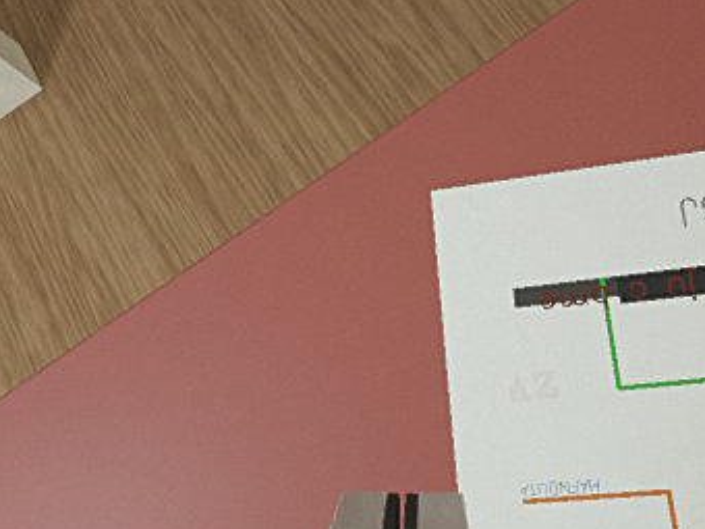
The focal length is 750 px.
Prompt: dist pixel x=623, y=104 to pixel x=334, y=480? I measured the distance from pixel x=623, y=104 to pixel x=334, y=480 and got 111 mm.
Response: Measured point to point, pixel x=623, y=104 and pixel x=334, y=480 are 111 mm apart.

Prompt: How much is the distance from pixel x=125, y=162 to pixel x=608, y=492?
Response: Measured point to point, pixel x=125, y=162 and pixel x=608, y=492 are 1006 mm apart.

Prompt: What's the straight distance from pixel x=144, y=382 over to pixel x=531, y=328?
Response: Taking depth into account, pixel x=144, y=382 and pixel x=531, y=328 are 96 mm apart.

